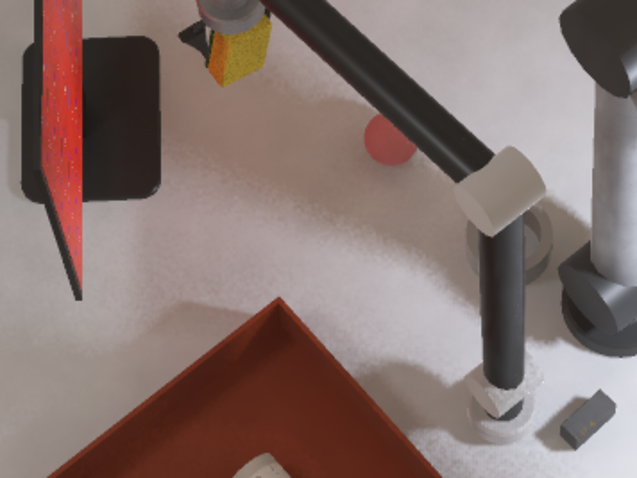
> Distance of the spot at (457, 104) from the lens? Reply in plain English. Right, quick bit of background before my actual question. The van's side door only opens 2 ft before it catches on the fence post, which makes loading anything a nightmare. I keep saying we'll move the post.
The range from the camera to the spot at (457, 104) is 11 ft.
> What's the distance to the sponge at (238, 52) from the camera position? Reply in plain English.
The sponge at (238, 52) has a depth from the camera of 10 ft.
